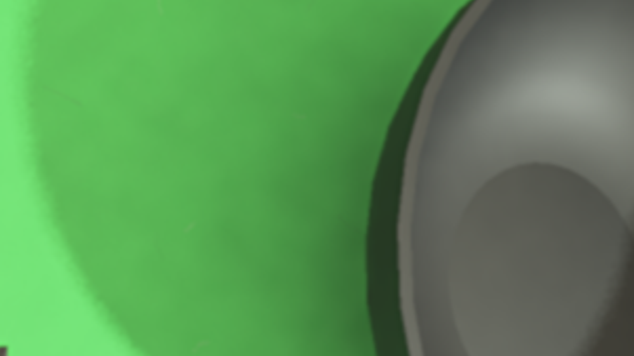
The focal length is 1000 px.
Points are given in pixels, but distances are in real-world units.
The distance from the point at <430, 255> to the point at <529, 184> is 1.7 inches.
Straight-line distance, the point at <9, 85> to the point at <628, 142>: 7.4 inches.
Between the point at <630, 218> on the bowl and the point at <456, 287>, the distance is 2.7 inches.
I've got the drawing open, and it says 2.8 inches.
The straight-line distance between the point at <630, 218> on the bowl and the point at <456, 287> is 2.8 inches.
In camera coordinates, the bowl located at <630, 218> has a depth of 12.8 inches.
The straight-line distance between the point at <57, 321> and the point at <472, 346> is 4.7 inches.
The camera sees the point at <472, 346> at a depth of 11.4 inches.
